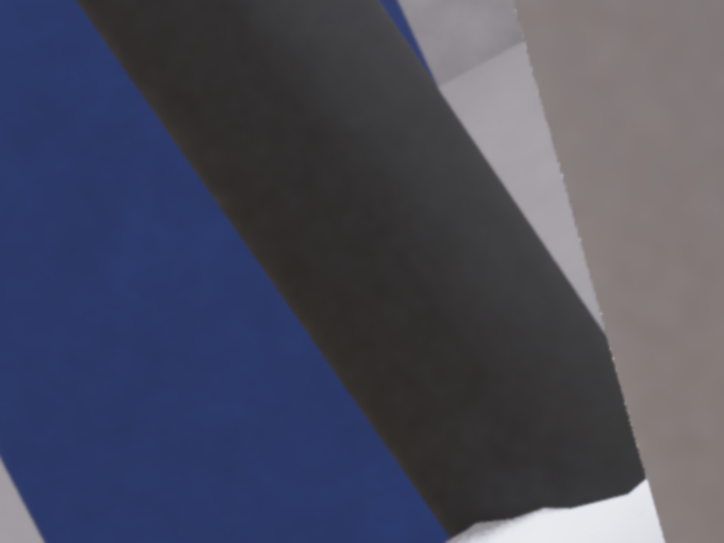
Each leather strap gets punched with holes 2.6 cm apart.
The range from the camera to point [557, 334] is 101.5 cm.
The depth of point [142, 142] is 282.8 cm.
